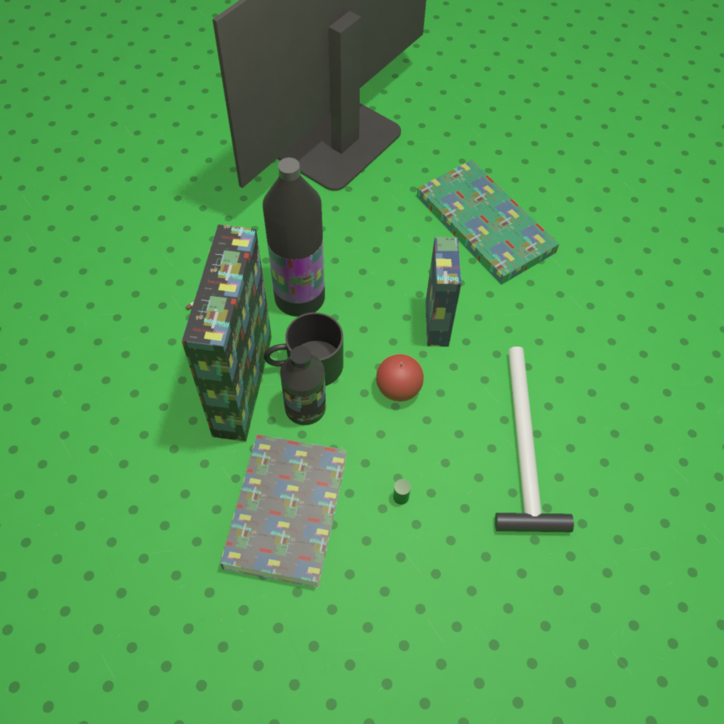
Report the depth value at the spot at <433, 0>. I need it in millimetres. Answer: 1840 mm
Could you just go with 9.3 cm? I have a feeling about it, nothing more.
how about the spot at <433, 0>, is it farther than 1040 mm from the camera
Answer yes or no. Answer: yes
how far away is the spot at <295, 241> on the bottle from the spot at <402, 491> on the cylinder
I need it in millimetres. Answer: 402 mm
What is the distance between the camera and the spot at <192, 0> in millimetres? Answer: 1826 mm
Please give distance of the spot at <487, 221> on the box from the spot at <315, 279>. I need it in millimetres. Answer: 359 mm
